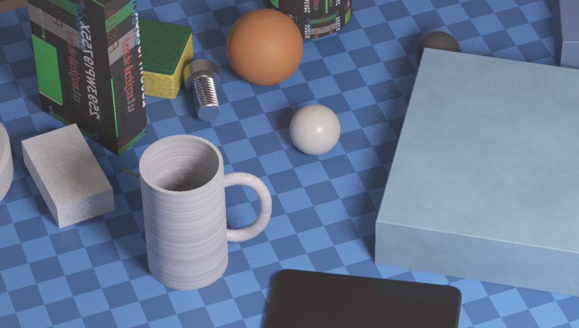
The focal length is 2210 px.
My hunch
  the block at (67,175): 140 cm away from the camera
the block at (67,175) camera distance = 182 cm
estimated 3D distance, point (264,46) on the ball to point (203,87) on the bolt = 6 cm
